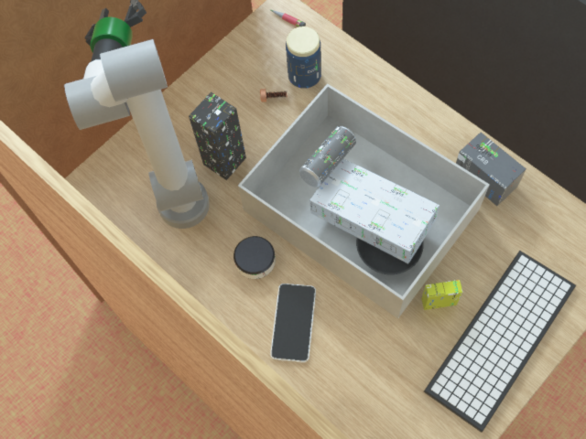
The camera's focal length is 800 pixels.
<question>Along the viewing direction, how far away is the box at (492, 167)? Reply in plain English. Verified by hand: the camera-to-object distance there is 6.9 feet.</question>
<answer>The camera sees the box at (492, 167) at a depth of 6.9 feet.</answer>
